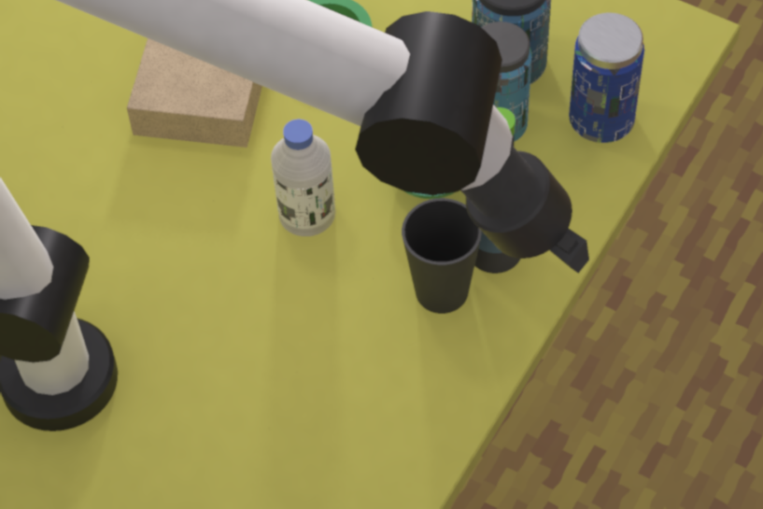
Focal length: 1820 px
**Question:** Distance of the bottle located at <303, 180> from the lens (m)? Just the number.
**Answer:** 1.88

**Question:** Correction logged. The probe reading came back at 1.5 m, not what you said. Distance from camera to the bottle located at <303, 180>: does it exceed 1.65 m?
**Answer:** nope

